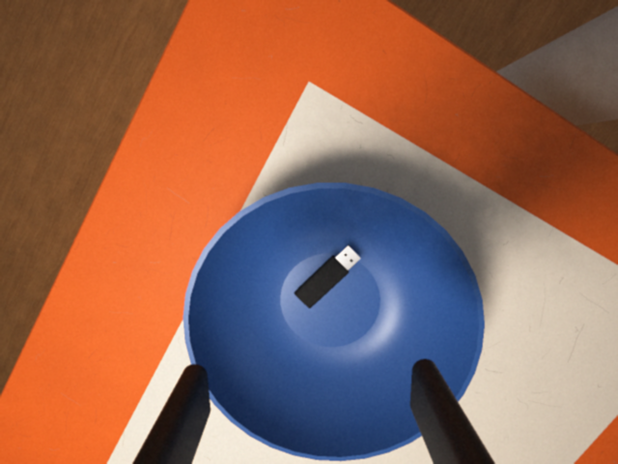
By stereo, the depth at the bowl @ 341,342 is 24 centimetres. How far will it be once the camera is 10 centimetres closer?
14 centimetres
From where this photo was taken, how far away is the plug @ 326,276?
roughly 22.3 centimetres
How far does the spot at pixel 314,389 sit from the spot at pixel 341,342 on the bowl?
roughly 3.5 centimetres
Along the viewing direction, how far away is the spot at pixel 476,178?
roughly 21.7 centimetres
